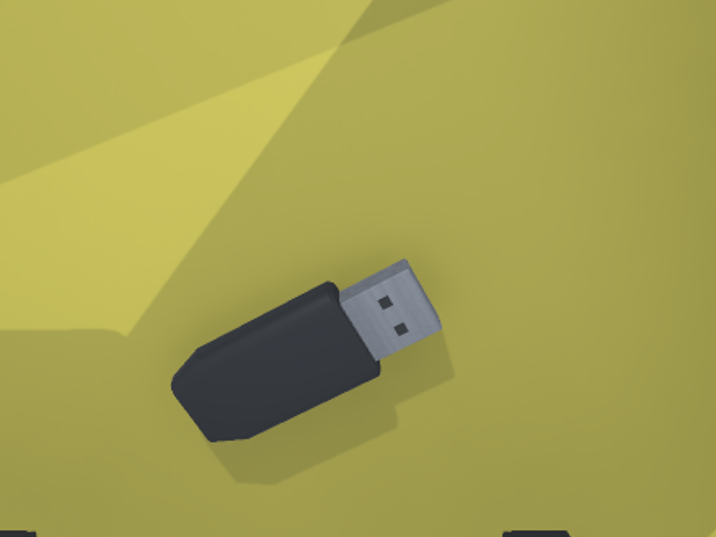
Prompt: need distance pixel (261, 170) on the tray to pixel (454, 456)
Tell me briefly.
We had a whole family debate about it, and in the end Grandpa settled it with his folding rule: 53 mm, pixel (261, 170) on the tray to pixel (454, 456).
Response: The Euclidean distance from pixel (261, 170) on the tray to pixel (454, 456) measures 53 mm.

